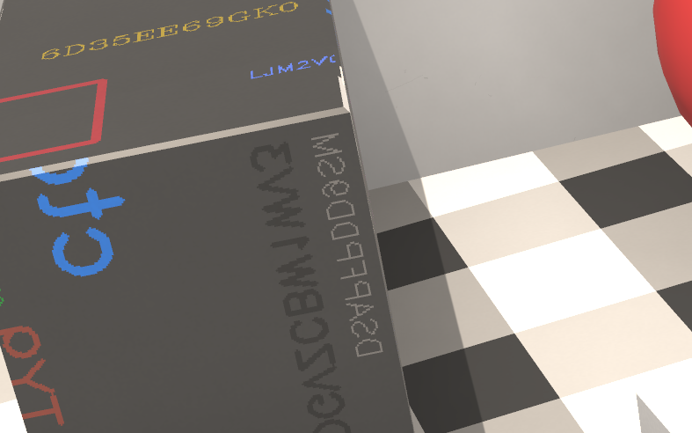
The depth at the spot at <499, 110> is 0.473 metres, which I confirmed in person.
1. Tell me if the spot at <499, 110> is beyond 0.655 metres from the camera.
No
